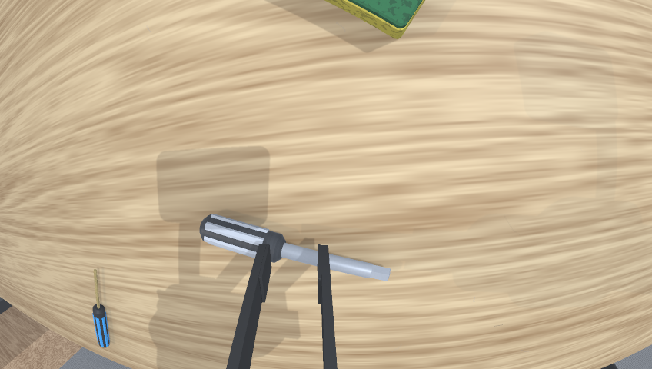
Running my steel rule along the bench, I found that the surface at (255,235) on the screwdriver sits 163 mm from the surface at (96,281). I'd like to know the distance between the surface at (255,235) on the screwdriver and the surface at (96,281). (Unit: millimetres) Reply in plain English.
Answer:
Using the given value, 163 mm.
